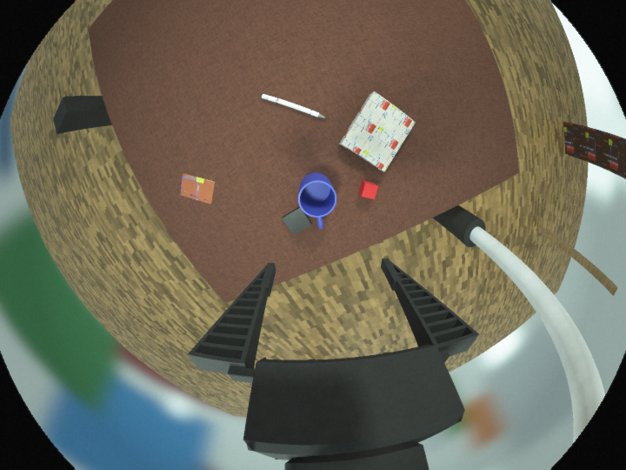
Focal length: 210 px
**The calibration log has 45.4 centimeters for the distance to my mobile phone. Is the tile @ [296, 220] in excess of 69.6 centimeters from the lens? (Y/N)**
N.

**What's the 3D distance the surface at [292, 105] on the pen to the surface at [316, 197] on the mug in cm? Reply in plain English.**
19.3 centimeters

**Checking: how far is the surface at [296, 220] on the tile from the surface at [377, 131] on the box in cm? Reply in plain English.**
~24.7 centimeters

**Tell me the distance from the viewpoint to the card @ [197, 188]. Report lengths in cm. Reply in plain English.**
Maybe 40.9 centimeters.

